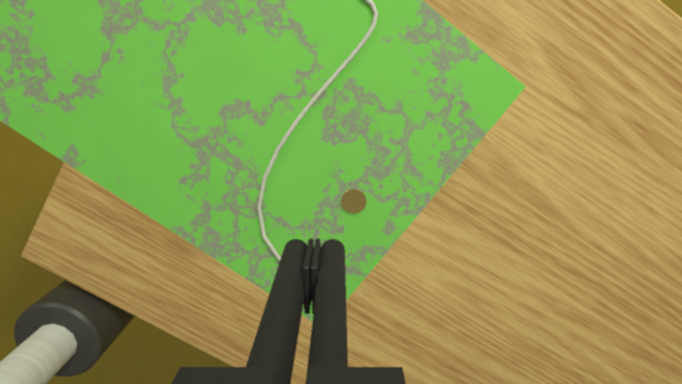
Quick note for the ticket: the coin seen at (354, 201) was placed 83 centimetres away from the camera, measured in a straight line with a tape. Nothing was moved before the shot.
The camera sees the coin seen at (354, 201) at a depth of 83 centimetres.
